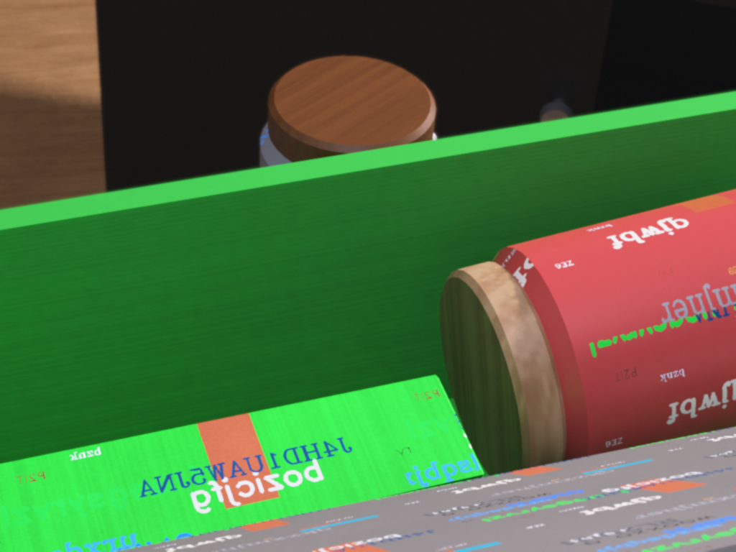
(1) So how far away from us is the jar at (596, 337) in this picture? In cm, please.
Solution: roughly 50.7 centimetres
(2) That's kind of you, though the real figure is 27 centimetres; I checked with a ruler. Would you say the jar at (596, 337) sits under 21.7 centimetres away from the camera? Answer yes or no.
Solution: no
